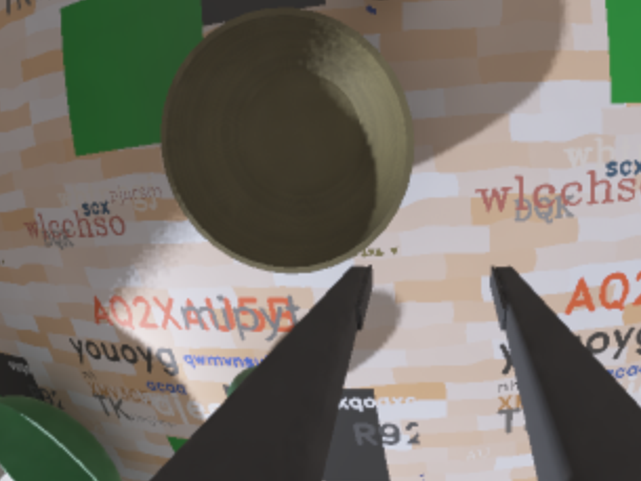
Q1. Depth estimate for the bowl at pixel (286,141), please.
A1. approximately 21.9 cm

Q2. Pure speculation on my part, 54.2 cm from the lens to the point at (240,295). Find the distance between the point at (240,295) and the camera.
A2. approximately 26.1 cm

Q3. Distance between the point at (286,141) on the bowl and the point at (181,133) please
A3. approximately 5.1 cm

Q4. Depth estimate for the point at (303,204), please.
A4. approximately 22.5 cm

